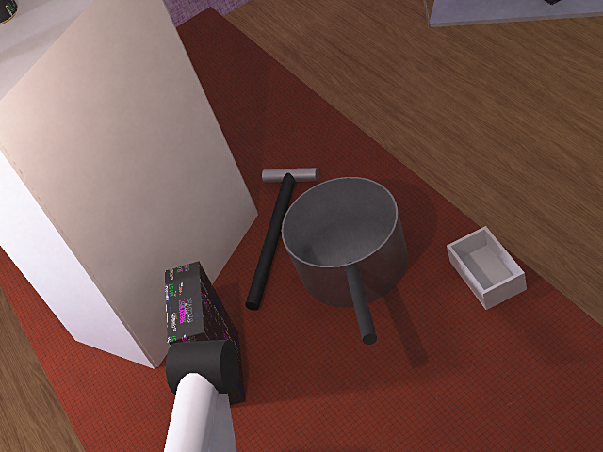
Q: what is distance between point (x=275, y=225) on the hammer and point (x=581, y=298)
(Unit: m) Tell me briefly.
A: Roughly 1.177 meters in a straight line.
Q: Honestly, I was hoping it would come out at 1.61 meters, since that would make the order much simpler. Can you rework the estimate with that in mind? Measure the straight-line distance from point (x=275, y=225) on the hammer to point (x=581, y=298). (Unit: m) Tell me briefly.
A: They're about 1.177 meters apart.
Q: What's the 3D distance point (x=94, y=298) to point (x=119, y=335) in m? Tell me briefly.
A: Looks like 0.111 meters.
